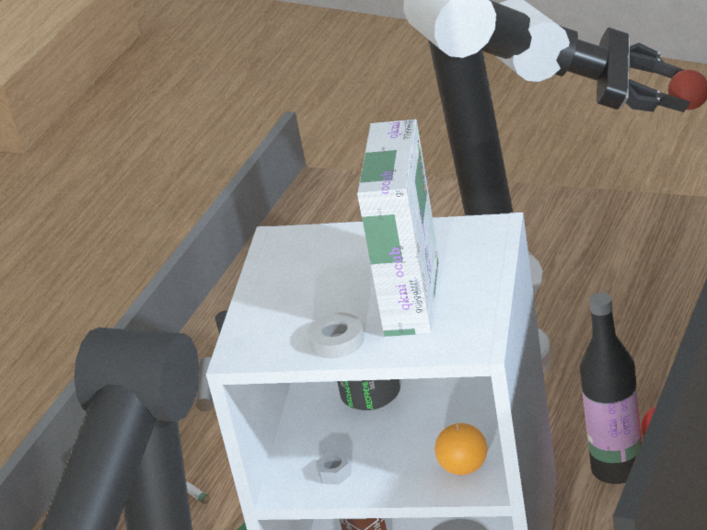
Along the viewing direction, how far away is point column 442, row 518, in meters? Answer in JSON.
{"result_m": 2.5}
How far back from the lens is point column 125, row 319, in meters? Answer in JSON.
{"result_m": 2.8}
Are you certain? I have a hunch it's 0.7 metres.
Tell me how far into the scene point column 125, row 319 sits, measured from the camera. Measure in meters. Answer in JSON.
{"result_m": 2.8}
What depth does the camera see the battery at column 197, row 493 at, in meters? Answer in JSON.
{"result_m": 2.6}
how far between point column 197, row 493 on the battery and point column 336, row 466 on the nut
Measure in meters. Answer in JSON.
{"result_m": 0.4}
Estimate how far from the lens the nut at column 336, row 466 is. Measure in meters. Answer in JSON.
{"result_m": 2.2}
